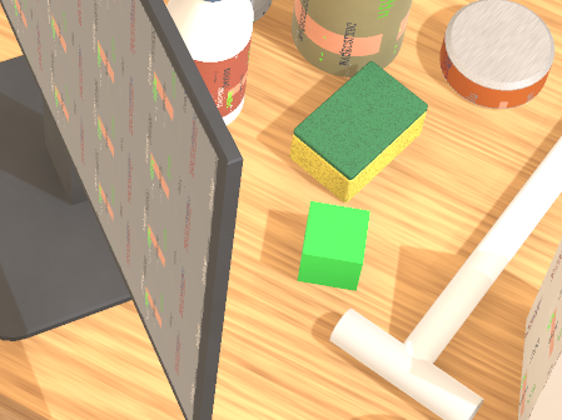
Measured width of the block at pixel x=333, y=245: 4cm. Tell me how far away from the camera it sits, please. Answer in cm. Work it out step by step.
Real size = 4.0 cm (as stated)
Endpoints: (304, 241), (364, 251)
Size in pixels = sqrt((364 - 304)^2 + (251 - 241)^2) = 61 px
Focal length ≈ 1800 px
Distance = focal length * real size / size in pixels = 1800 * 4.0 / 61 = 118.0 cm
